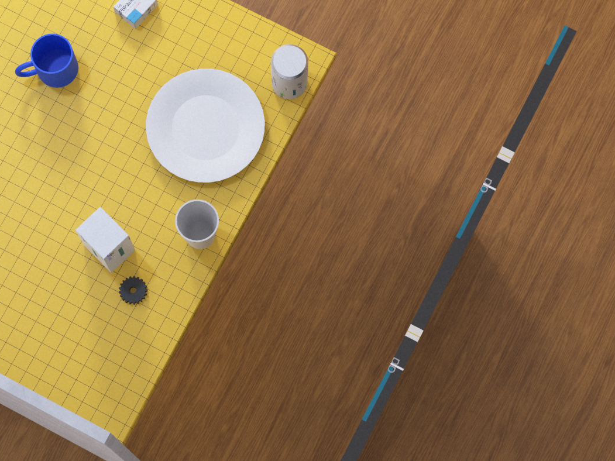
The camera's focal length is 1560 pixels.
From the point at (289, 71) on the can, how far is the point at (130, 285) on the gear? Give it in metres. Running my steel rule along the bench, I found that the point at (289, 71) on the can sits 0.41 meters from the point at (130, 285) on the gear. 0.41
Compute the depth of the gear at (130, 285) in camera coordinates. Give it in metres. 2.4
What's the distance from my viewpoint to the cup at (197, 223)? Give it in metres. 2.43
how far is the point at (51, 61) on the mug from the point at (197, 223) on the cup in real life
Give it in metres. 0.36
